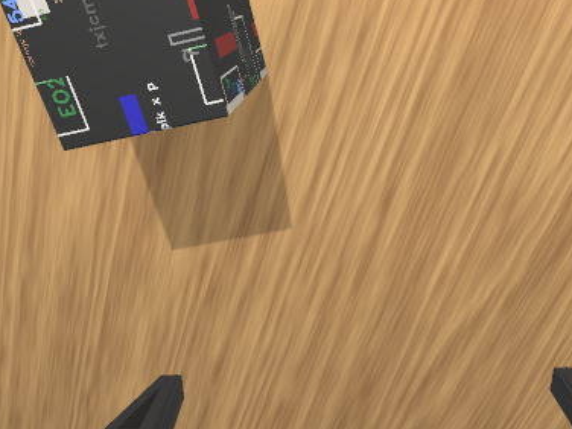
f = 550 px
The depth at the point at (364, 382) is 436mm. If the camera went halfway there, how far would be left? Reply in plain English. That comes to 218mm.
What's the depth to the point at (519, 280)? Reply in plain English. That's 386mm.
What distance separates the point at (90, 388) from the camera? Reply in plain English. It's 468mm away.
